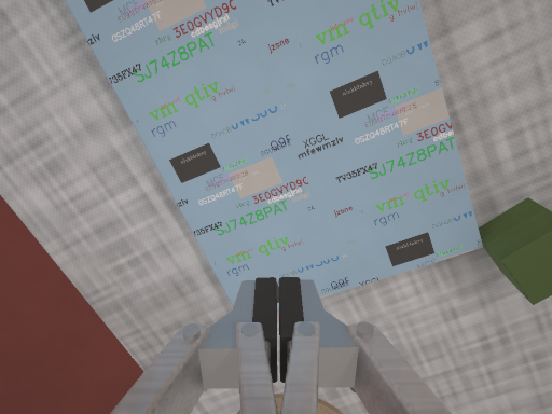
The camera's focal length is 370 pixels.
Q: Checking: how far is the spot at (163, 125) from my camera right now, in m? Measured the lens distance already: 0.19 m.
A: 0.19 m
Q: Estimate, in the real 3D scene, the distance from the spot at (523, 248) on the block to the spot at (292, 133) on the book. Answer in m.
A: 0.13 m
